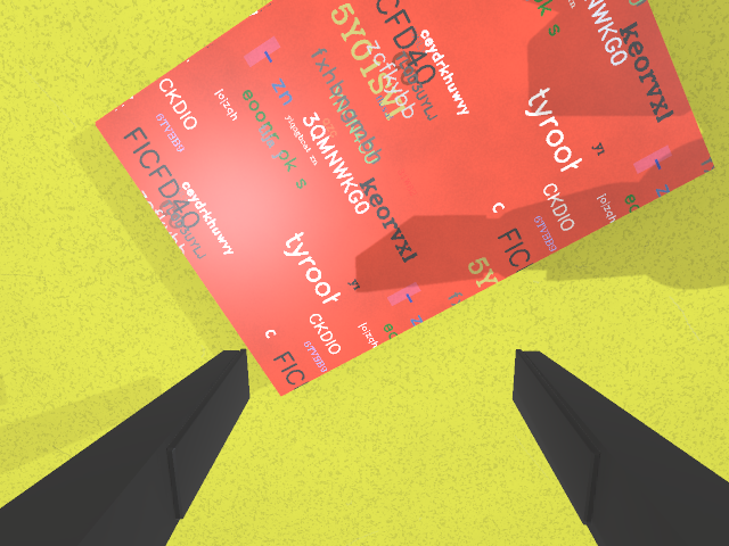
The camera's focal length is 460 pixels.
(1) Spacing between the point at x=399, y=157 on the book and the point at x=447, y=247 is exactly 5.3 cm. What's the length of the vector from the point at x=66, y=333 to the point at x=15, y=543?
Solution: It comes to 25 cm.
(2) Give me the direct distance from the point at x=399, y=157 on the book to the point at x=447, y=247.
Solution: Straight line: 5.3 cm.
